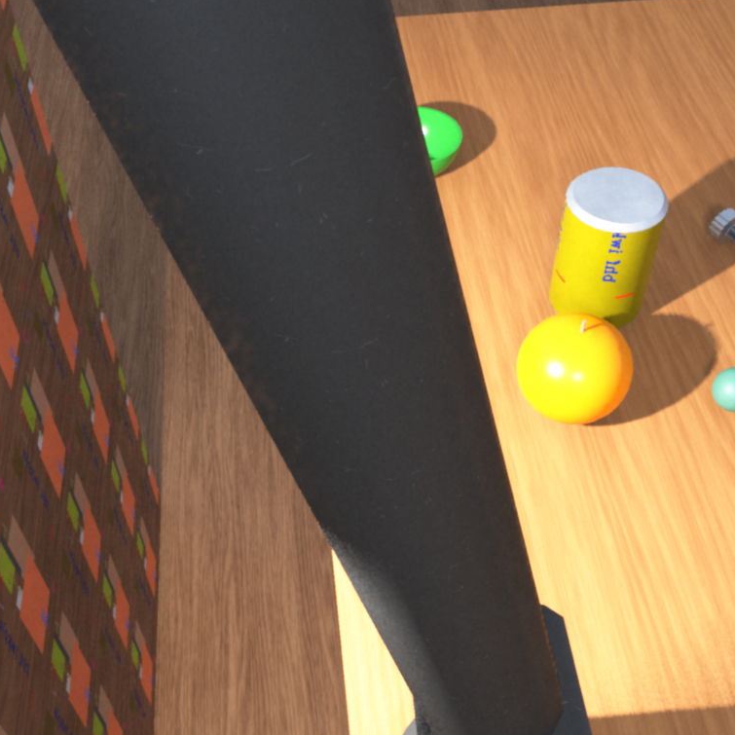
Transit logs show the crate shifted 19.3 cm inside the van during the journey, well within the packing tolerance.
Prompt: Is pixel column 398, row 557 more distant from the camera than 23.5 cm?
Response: yes

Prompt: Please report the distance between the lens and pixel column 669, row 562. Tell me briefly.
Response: Measured from the camera, pixel column 669, row 562 is 65.4 cm away.

